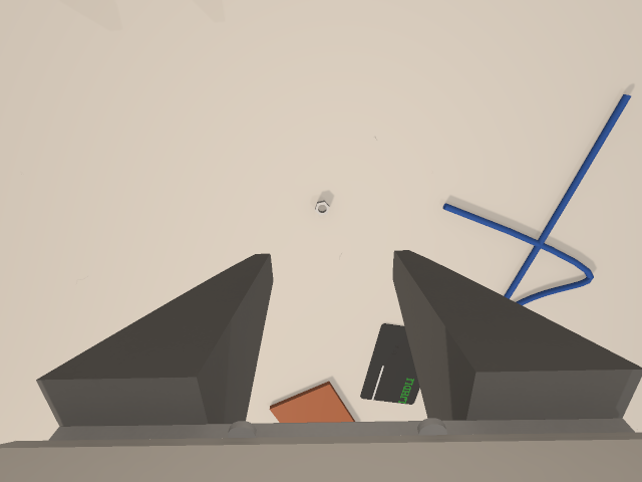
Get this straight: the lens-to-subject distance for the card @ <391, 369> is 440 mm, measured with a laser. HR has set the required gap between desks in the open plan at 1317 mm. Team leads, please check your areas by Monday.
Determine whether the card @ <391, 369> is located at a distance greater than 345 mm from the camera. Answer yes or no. yes
